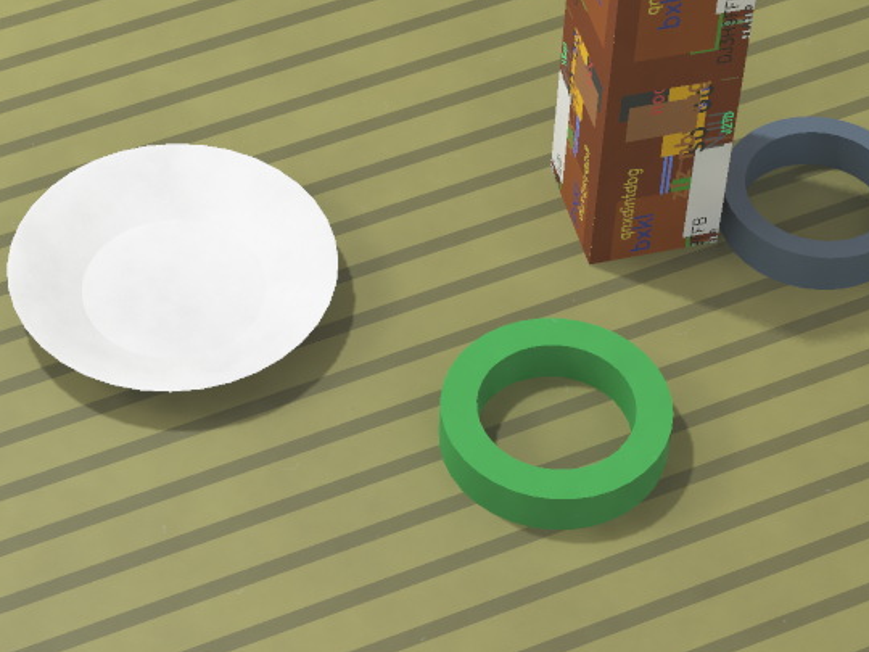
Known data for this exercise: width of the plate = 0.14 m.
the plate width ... 0.14 m.
